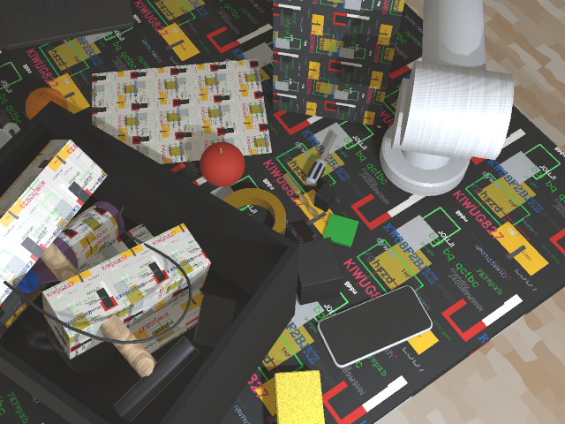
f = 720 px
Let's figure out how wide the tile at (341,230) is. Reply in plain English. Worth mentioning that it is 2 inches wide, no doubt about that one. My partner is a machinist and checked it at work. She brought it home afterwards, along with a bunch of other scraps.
2 inches wide.
